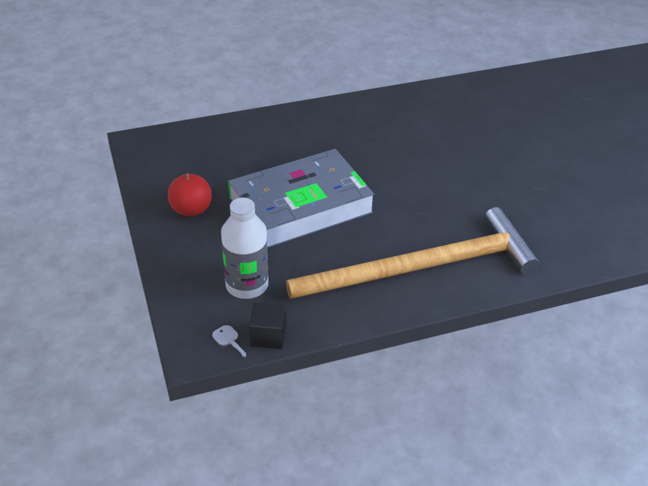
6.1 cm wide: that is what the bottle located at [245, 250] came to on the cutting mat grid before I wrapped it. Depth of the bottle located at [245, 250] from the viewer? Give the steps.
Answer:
Real size ≈ 6.1 cm (your figure)
Edge pixels: (223, 250), (266, 246)
Apparent size = √((266 − 223)² + (250 − 246)²) = 43 px
Focal length ≈ 850 px
Depth = focal length × real size ÷ apparent size = 850 × 6.1 ÷ 43 = 120.6 cm
